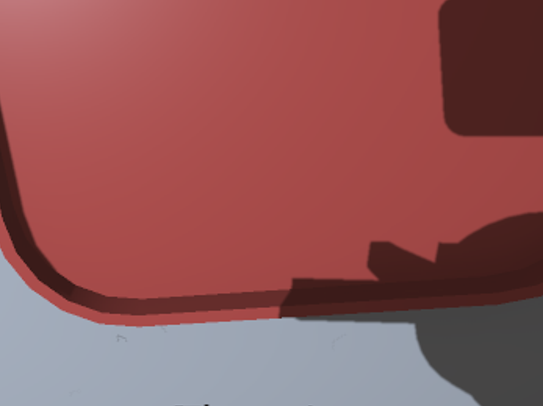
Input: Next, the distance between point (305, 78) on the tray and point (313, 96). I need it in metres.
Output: 0.006 m
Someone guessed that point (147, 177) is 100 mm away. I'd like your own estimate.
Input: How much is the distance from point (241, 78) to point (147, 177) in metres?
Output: 0.047 m
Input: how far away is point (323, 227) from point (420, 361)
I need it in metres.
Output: 0.072 m
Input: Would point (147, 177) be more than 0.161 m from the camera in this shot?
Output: yep
